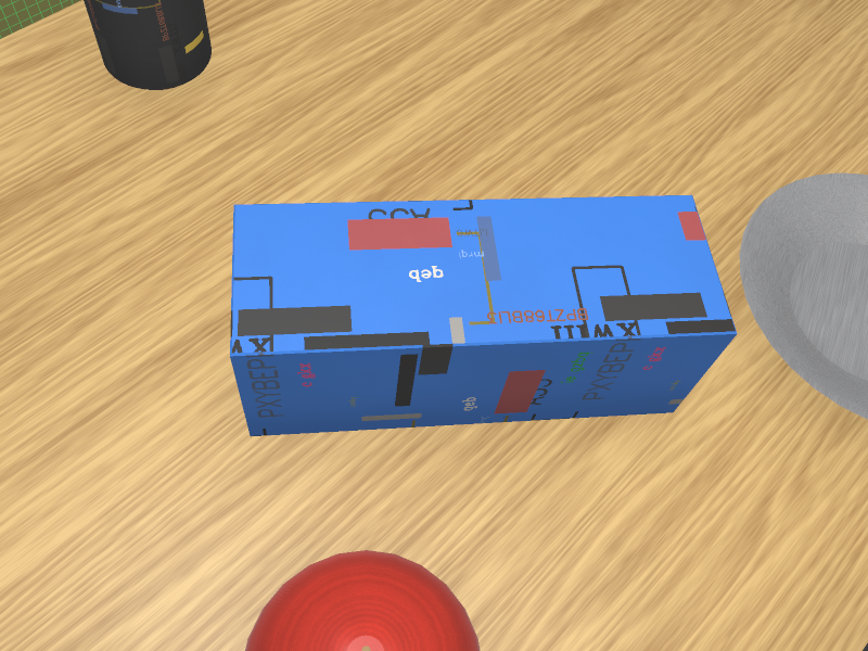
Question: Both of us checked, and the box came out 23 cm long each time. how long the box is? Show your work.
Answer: Actual size ≈ 23.0 cm, as given
There's nothing to calculate: the length is 23.0 cm.
